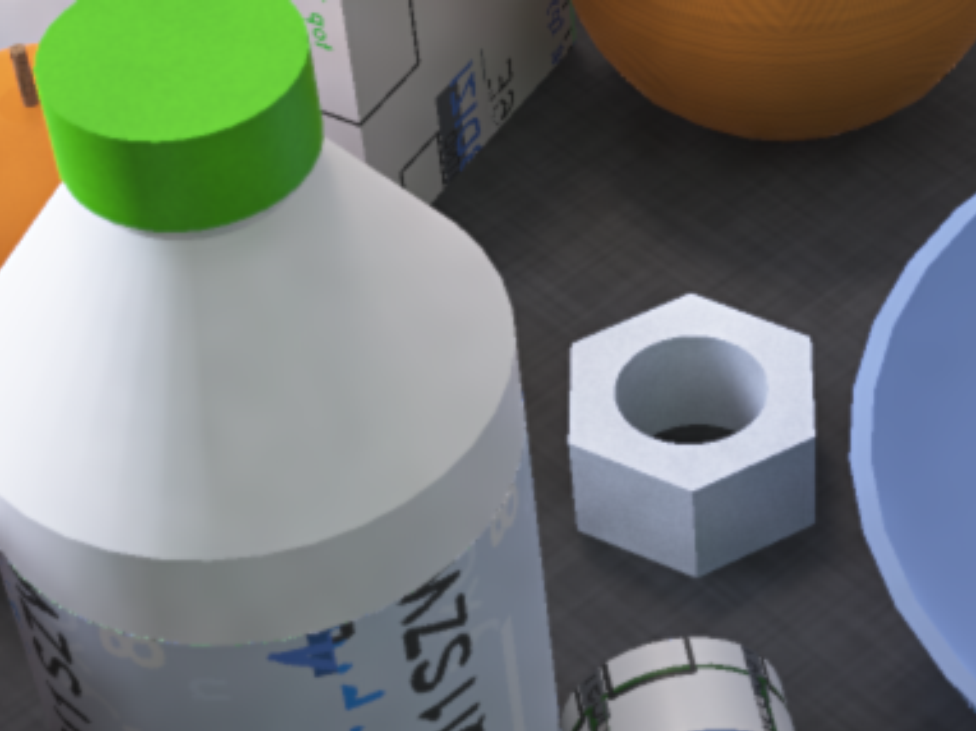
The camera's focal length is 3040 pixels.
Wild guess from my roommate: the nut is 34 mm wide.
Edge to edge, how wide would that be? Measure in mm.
38 mm
